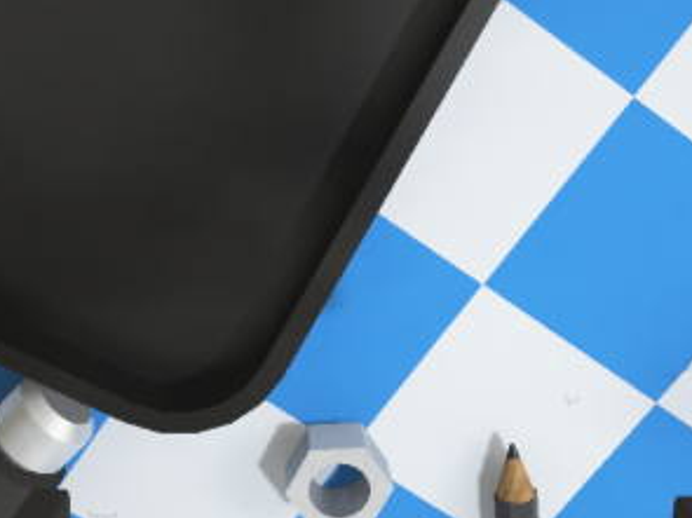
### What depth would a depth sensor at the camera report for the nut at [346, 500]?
About 7.2 inches from the camera.

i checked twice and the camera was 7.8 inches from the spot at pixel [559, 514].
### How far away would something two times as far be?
That would be 15.6 inches.

